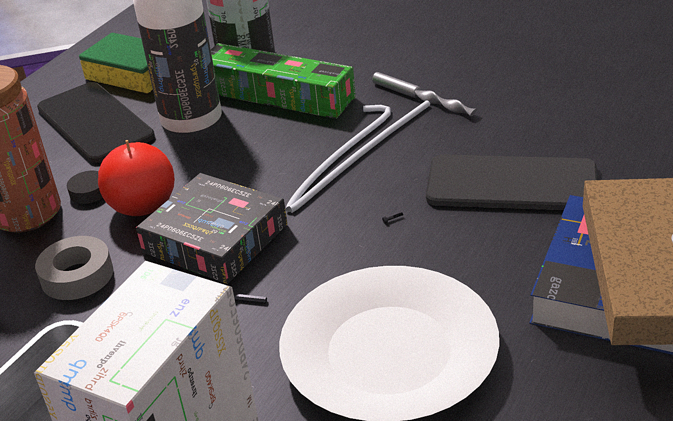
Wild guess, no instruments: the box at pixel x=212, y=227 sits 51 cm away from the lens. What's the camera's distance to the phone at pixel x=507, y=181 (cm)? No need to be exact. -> 88
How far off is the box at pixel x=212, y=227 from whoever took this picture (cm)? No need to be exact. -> 83
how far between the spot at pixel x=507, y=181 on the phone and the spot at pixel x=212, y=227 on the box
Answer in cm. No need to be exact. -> 26
